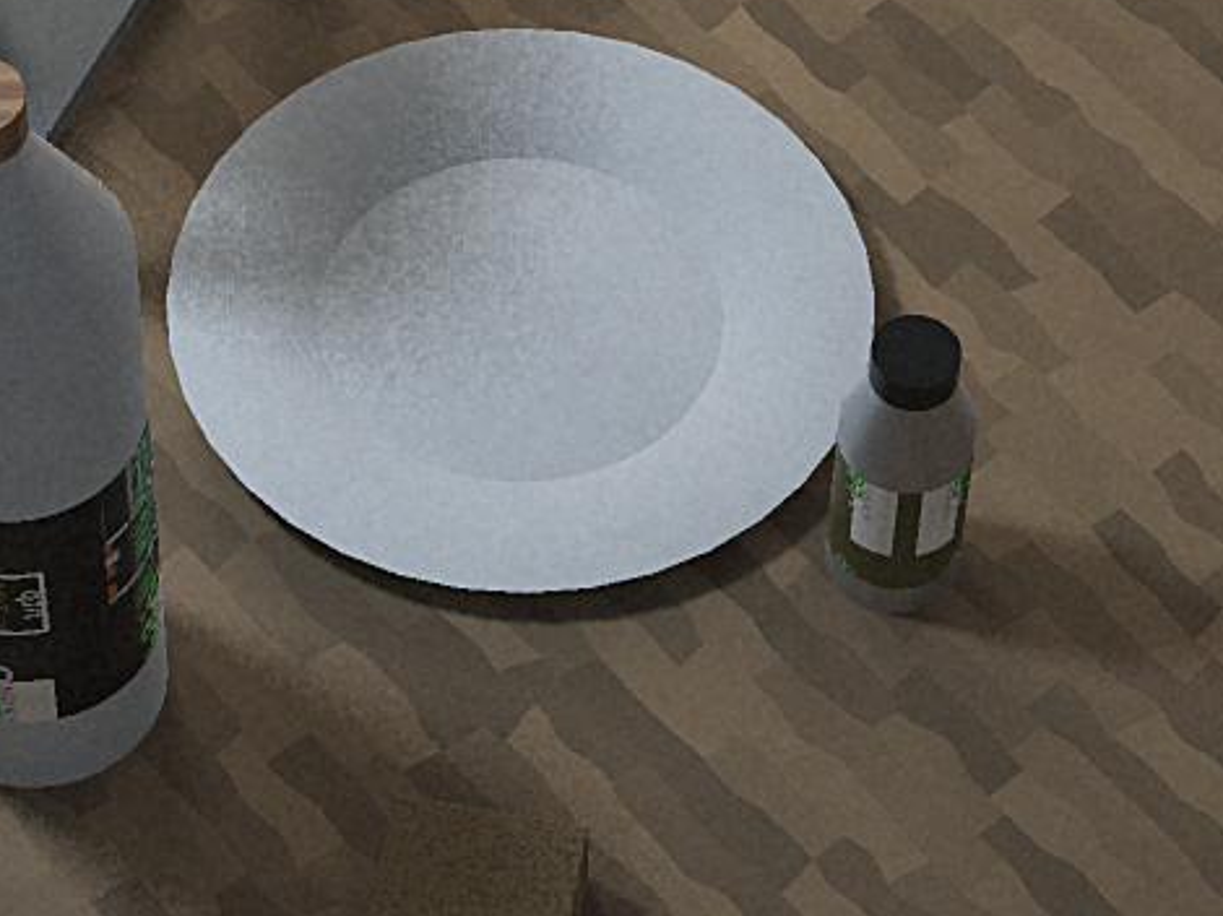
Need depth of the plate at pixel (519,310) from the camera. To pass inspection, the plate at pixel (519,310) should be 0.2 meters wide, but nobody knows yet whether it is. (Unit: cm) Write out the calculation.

Physical size ≈ 25.1 cm
Edges: (167, 310), (873, 310)
Size in the image = 873 - 167 = 706 px
Focal length ≈ 5190 px
Distance = focal length × physical size / size in the image = 5190 × 25.1 / 706 = 184.5 cm
